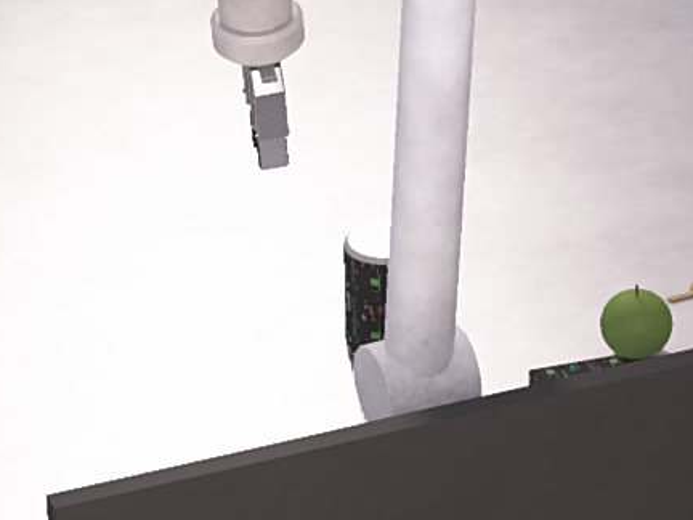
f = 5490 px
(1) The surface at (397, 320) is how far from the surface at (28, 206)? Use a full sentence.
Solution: As the crow flies, the surface at (28, 206) to the surface at (397, 320) is 2.4ft.
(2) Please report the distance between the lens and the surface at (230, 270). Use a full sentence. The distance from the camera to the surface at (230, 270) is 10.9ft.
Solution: The range from the camera to the surface at (230, 270) is 10.9ft.
